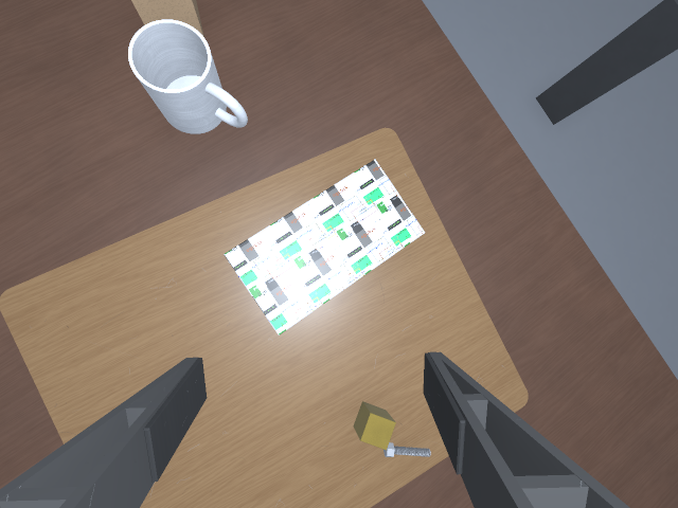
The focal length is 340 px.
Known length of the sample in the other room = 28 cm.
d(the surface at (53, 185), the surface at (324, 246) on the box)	28 cm
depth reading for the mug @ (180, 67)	35 cm
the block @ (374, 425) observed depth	33 cm
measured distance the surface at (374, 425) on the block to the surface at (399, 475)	8 cm
